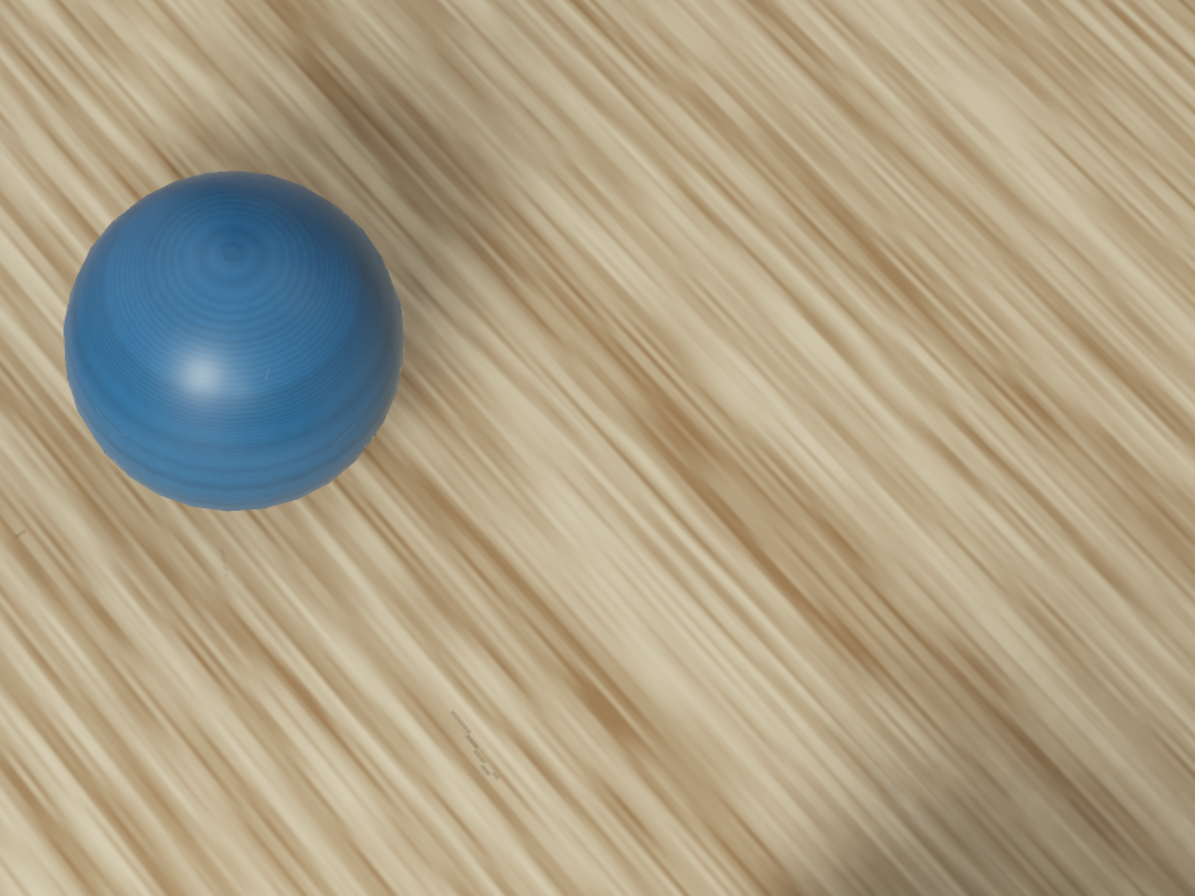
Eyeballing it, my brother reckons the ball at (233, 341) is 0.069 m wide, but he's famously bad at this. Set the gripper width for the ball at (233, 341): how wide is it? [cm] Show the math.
Depth ≈ 34.0 cm
Endpoints: (64, 340), (403, 340)
Apparent size = 403 - 64 = 339 px
Focal length ≈ 3520 px
Real size = depth × apparent size / focal length = 34.0 × 339 / 3520 = 3.3 cm
